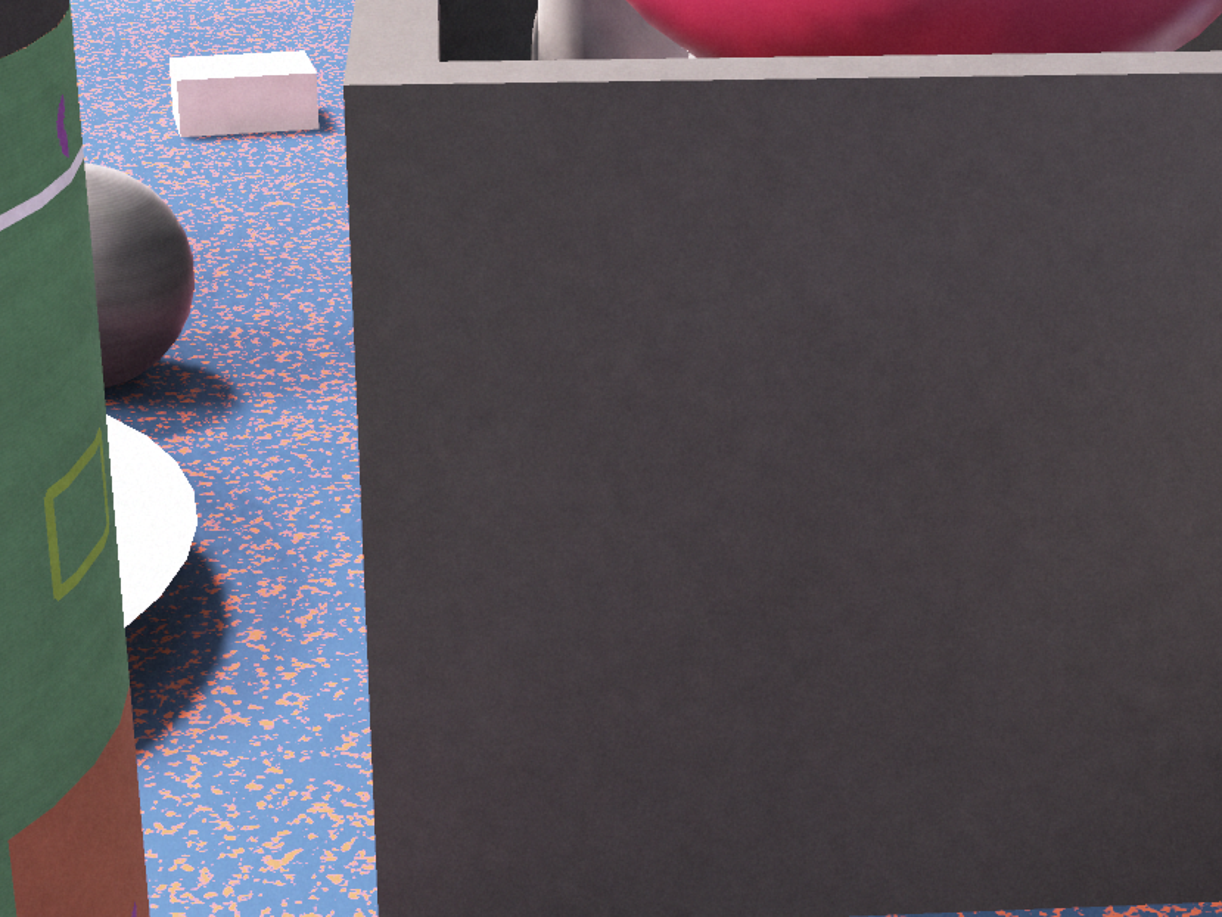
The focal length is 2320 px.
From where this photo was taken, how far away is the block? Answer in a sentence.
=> The camera is 70.9cm from the block.
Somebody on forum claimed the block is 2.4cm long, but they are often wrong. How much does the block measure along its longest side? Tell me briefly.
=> 4.3cm, roughly.
